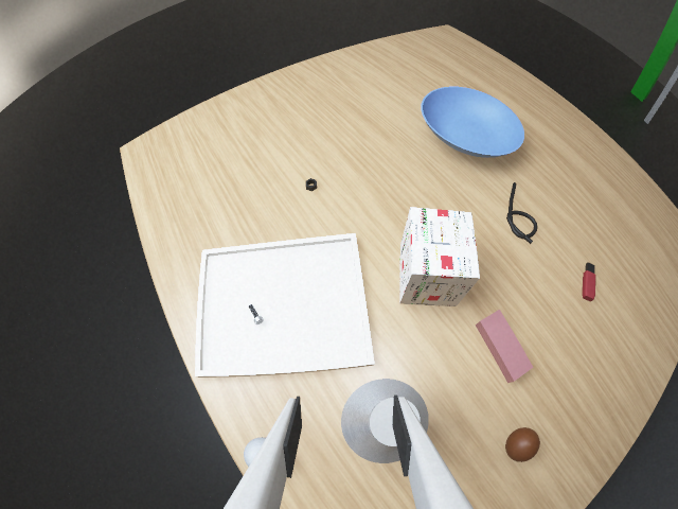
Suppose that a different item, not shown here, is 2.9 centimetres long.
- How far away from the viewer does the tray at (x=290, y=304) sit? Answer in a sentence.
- Seen from the camera, the tray at (x=290, y=304) lies at a depth of 38.7 centimetres.
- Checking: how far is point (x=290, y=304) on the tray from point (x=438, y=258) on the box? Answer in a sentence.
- Measured point to point, point (x=290, y=304) on the tray and point (x=438, y=258) on the box are 17.9 centimetres apart.
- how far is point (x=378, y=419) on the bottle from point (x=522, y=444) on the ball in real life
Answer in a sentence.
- The 3D distance between point (x=522, y=444) on the ball and point (x=378, y=419) on the bottle comes to 21.6 centimetres.
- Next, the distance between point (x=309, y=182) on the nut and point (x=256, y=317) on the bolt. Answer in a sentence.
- The straight-line distance between point (x=309, y=182) on the nut and point (x=256, y=317) on the bolt is 21.3 centimetres.
